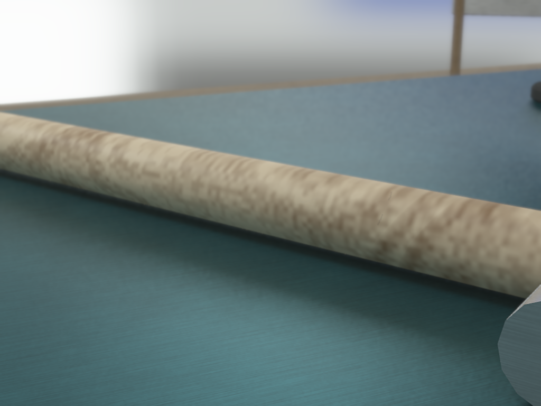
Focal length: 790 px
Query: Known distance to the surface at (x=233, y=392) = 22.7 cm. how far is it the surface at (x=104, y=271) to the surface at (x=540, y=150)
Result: 30.2 cm
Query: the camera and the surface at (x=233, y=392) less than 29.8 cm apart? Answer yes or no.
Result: yes
